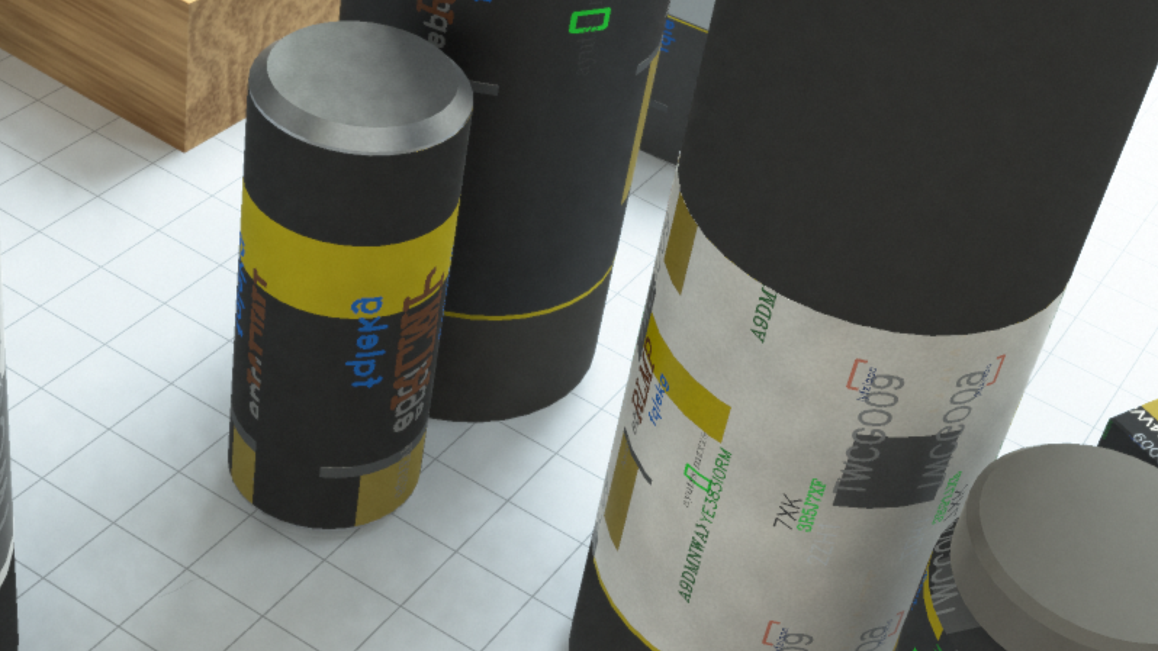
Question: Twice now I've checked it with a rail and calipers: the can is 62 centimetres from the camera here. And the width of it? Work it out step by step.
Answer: Depth = 62.0 cm (your figure)
Edge pixels: (239, 270), (447, 282)
Size in the image = sqrt((447 - 239)^2 + (282 - 270)^2) = 208 px
Focal length: about 1890 px
Real size = depth * size in the image / focal length = 62.0 * 208 / 1890 = 6.8 cm
